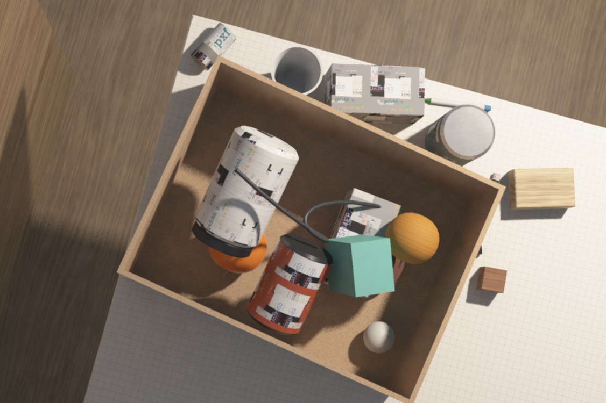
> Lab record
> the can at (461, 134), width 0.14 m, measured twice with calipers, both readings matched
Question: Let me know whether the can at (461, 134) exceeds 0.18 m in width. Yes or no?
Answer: No

